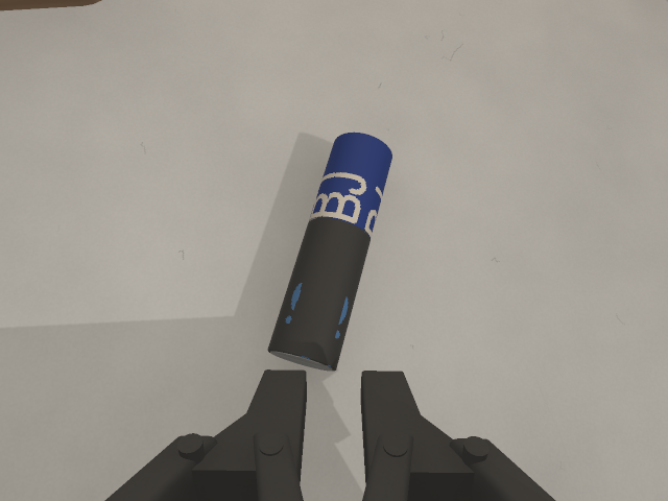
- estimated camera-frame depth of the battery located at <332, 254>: 12cm
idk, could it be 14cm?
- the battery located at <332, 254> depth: 12cm
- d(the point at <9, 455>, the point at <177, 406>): 4cm
